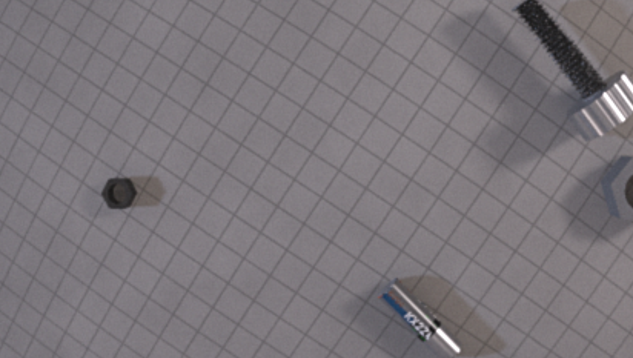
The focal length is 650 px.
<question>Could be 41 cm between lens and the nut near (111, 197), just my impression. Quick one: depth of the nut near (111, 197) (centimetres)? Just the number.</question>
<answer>34.4</answer>
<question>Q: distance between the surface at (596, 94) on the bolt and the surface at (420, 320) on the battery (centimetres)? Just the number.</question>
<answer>14.3</answer>
